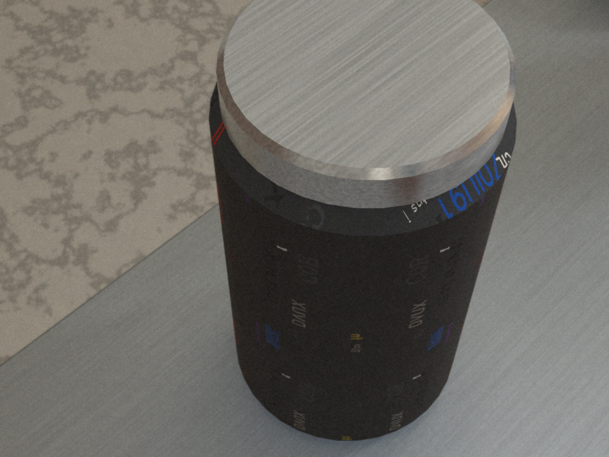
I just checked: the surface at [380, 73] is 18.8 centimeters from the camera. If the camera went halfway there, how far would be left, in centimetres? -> 9.4 centimeters
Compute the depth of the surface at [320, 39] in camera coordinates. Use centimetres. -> 19.4 centimeters
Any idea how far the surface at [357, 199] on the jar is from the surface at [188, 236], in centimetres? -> 14.5 centimeters
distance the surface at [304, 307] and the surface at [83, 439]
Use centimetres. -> 9.9 centimeters
